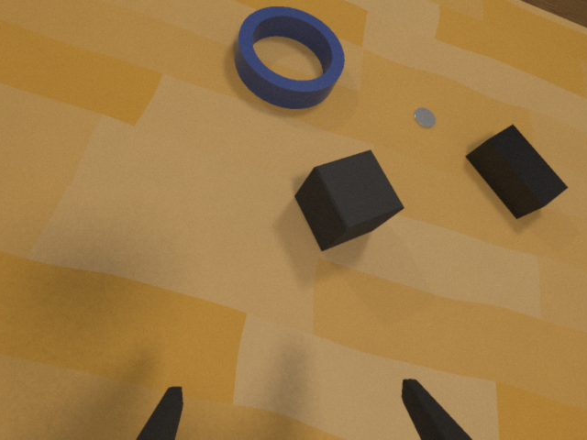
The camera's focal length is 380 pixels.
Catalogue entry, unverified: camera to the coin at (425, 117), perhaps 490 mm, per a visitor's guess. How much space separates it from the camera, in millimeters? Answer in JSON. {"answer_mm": 391}
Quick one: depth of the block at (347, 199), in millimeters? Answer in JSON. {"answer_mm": 268}
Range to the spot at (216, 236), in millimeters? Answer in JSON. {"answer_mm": 283}
